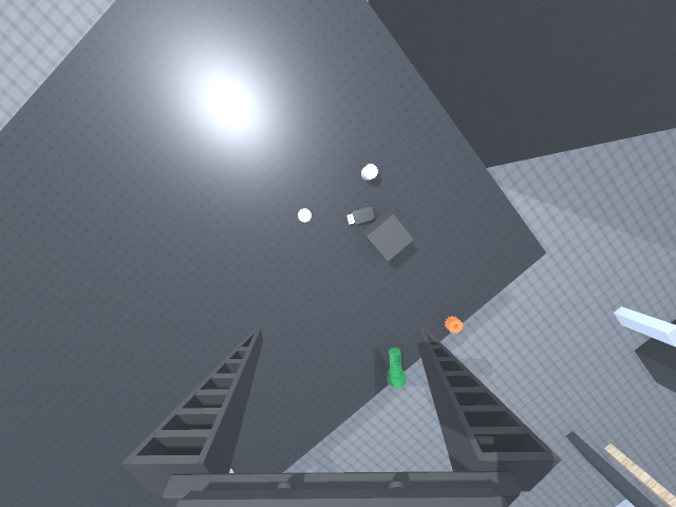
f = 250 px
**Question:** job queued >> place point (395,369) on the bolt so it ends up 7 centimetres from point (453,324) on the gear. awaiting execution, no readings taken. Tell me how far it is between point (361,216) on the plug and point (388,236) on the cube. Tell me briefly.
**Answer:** I'd say 5.5 centimetres.

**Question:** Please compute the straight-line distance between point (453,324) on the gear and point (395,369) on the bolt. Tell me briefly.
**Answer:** I'd say 12.1 centimetres.

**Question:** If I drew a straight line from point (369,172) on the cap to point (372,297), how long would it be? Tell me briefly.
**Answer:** roughly 19.5 centimetres

